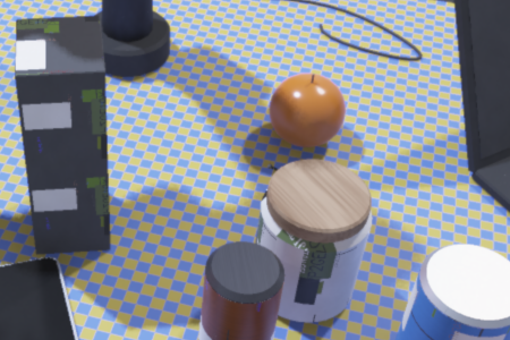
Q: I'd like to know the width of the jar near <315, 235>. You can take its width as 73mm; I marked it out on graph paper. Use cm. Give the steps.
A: Real size = 7.3 cm (as stated)
Answer: 7.3 cm
